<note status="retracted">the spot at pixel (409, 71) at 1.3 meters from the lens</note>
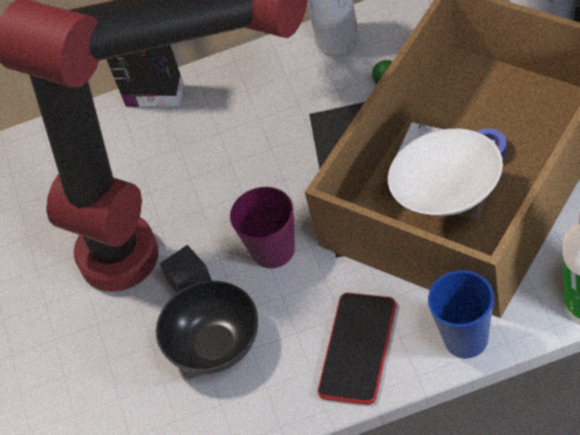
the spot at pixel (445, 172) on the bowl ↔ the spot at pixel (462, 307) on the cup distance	0.18 meters.
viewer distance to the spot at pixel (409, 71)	1.93 meters.
